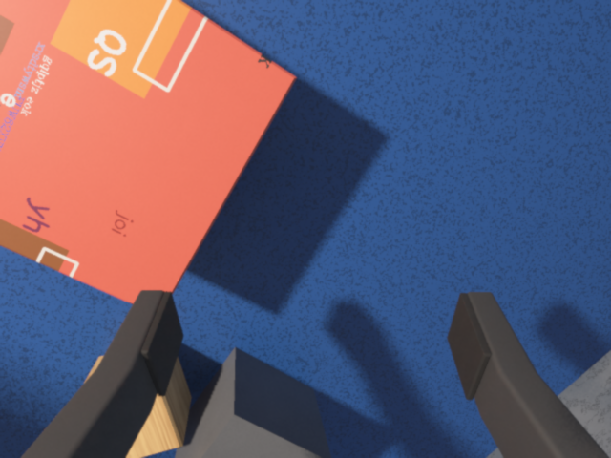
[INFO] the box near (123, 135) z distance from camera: 5.5 inches
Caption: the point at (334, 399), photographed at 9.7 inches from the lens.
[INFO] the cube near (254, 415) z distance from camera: 7.3 inches
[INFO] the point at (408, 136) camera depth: 8.3 inches
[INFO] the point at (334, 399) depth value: 9.7 inches
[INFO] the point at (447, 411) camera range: 10.3 inches
